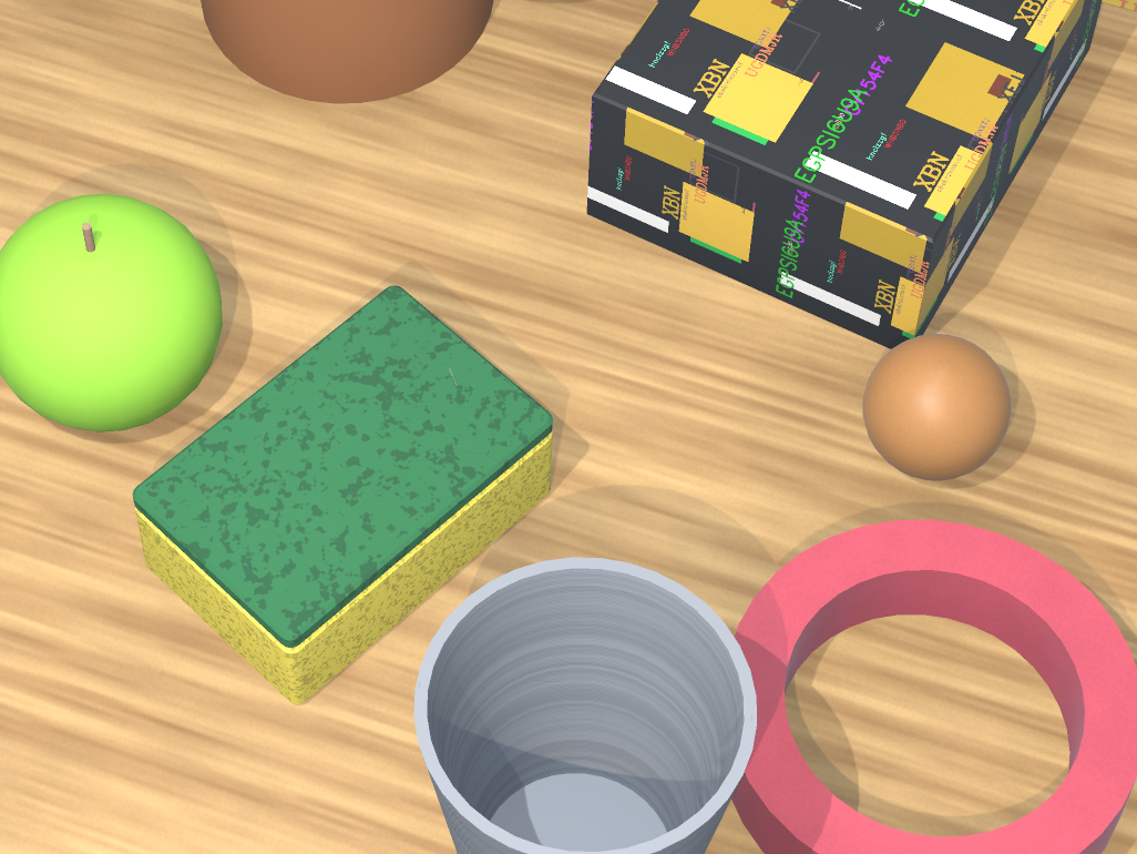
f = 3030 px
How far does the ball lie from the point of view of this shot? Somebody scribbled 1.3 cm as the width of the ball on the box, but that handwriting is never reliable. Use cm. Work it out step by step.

True span: about 3.9 cm
Edges: (885, 458), (988, 355)
Apparent span = sqrt((988 - 885)^2 + (458 - 355)^2) = 146 px
Distance from the camera = focal length * true span / apparent span = 3030 * 3.9 / 146 = 80.9 cm
